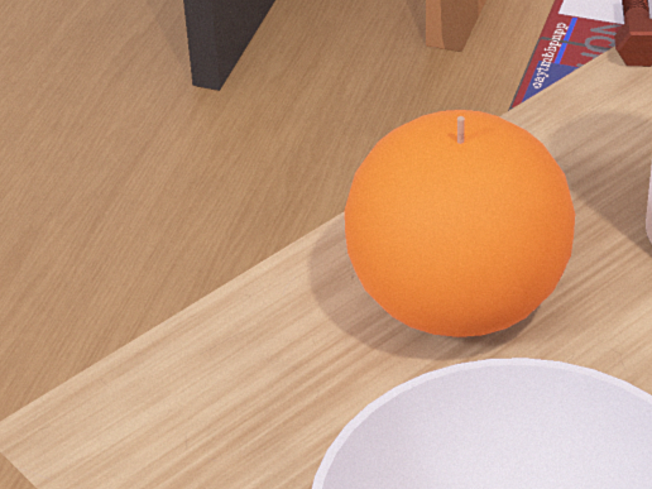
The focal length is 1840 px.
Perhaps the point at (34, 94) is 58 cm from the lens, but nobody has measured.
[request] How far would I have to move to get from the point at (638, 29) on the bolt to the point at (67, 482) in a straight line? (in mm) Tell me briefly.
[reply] About 318 millimetres apart.
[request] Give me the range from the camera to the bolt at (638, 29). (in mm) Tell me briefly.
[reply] I'd say 780 millimetres.
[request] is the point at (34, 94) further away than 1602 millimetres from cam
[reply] yes
